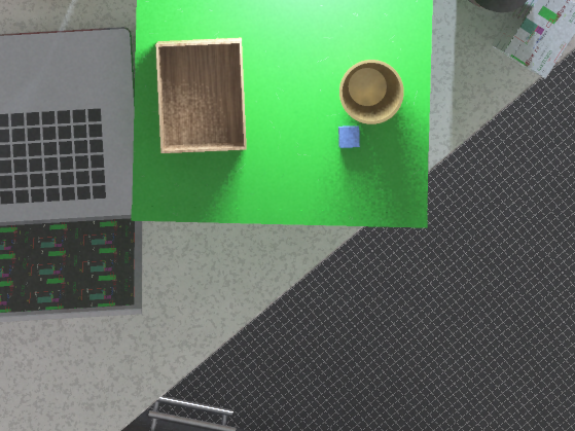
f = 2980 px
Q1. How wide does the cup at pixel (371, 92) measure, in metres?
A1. about 0.07 m

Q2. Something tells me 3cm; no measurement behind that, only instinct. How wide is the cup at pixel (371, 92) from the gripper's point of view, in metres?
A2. about 0.07 m

